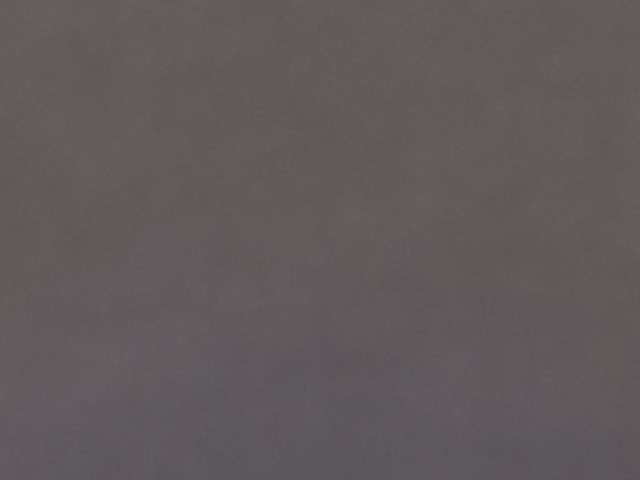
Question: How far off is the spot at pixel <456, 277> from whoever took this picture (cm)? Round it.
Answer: 37

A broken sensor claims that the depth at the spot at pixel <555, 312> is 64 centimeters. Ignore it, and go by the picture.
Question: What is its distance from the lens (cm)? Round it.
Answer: 38

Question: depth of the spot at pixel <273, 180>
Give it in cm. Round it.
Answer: 35

